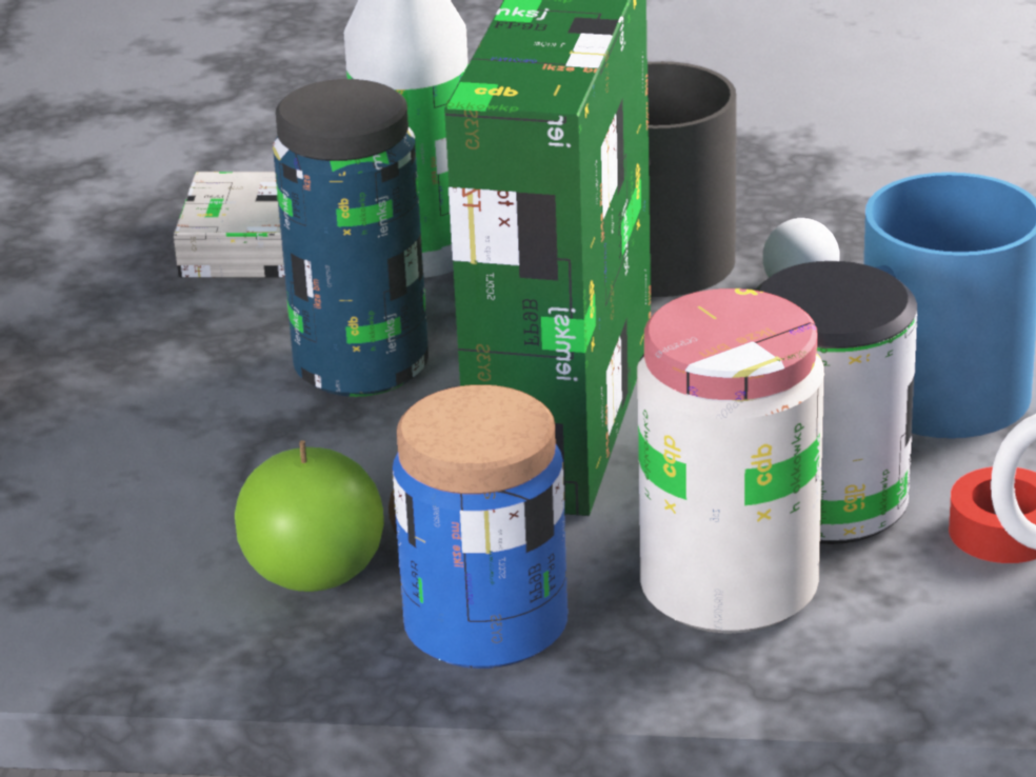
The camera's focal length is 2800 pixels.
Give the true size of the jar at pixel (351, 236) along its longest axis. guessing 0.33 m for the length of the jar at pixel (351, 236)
0.15 m

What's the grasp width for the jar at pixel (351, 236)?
0.07 m

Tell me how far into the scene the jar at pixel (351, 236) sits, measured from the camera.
1.33 m

